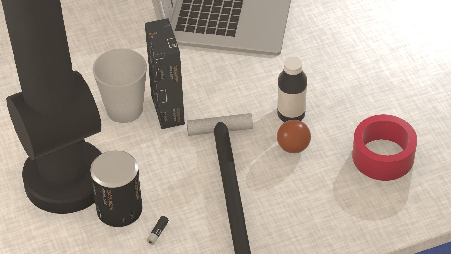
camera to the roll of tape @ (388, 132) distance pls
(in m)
2 m

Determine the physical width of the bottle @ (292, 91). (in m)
0.05 m

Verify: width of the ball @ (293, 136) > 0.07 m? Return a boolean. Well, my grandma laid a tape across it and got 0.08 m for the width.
true

